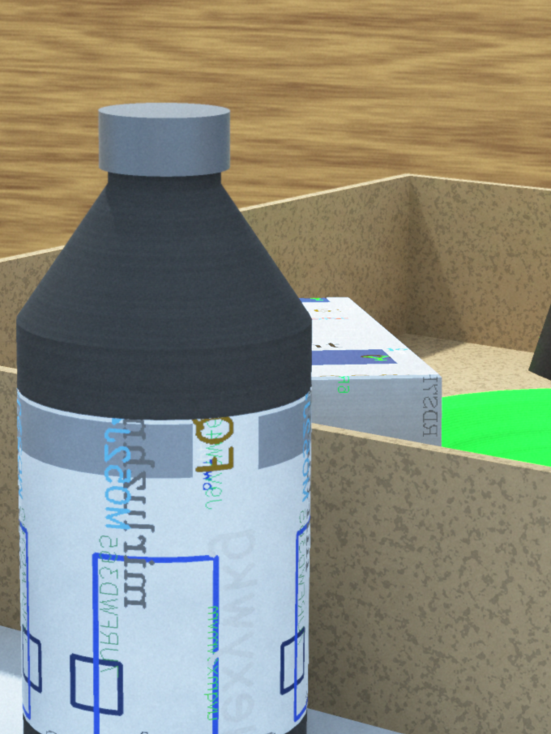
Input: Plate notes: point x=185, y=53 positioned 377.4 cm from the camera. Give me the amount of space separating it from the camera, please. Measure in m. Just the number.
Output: 3.774
